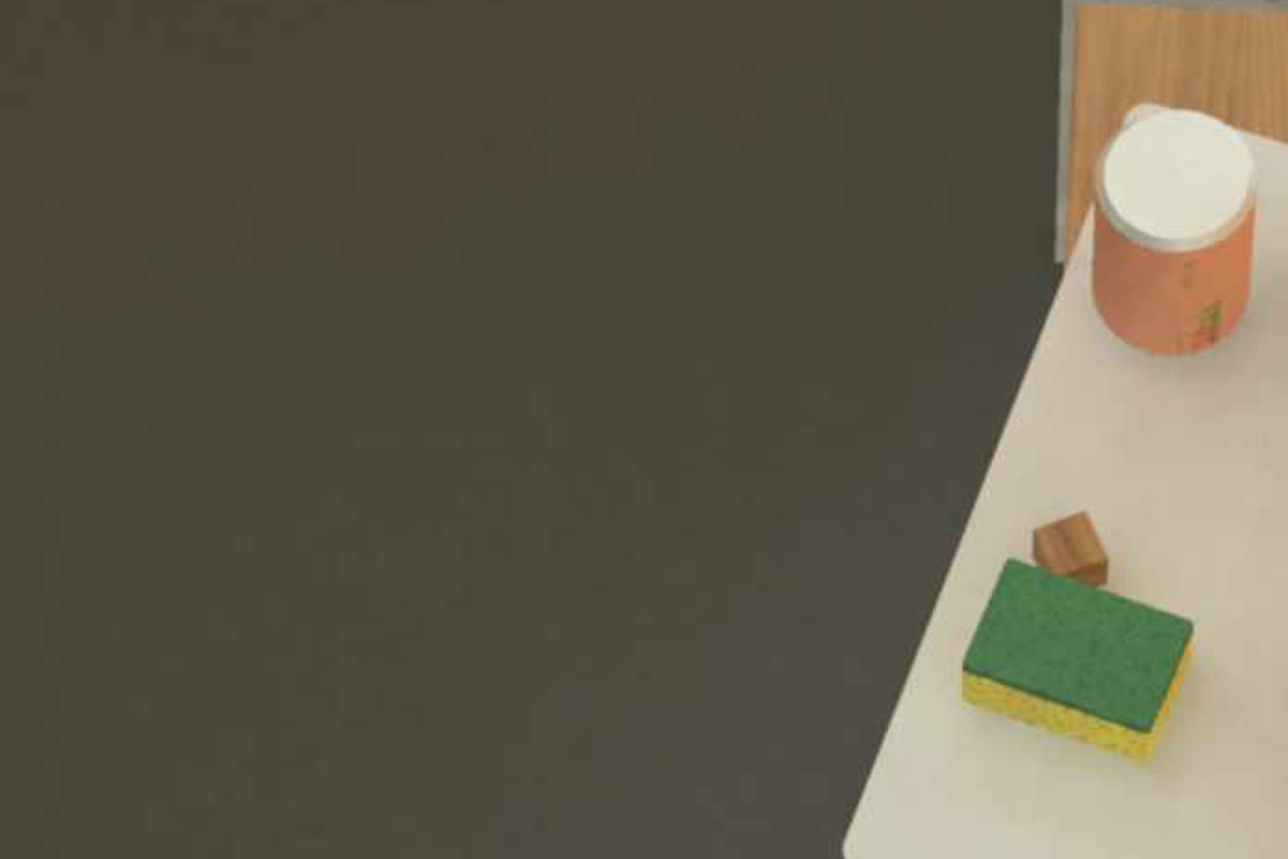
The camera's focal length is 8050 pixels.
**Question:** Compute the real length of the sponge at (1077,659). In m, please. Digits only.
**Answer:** 0.1

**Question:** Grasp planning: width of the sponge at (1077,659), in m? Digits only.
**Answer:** 0.07

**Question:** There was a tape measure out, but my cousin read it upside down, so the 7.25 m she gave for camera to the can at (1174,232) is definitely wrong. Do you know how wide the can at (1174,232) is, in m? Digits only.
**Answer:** 0.07

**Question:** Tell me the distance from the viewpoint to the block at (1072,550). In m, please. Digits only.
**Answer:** 3.68

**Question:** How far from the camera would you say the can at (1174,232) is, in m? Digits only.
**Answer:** 3.66

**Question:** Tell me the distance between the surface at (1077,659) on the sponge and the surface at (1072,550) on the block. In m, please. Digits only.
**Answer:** 0.06

